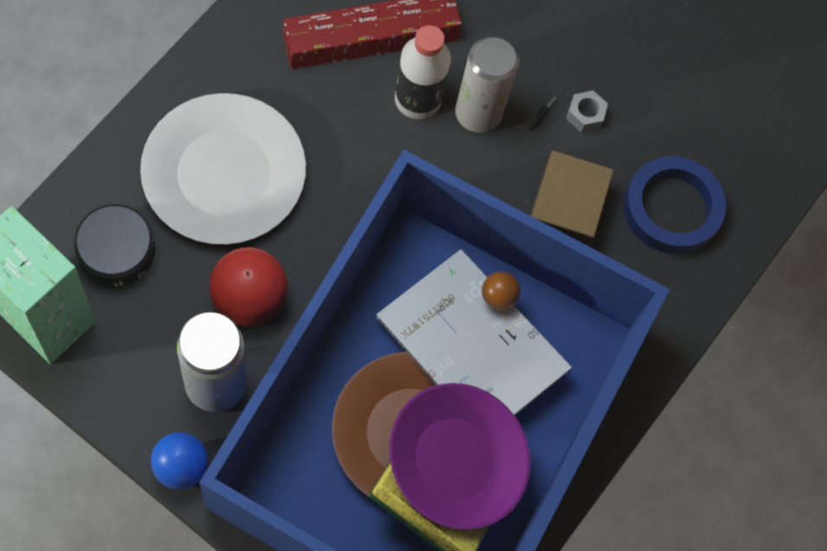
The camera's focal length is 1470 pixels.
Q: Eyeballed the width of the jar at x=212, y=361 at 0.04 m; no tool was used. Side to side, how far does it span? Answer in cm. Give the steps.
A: Depth: about 141.5 cm
Edge pixels: (180, 365), (244, 358)
Span in pixels = sqrt((244 - 180)^2 + (365 - 358)^2) = 64 px
Physical span = depth * span in pixels / focal length = 141.5 * 64 / 1470 = 6.2 cm
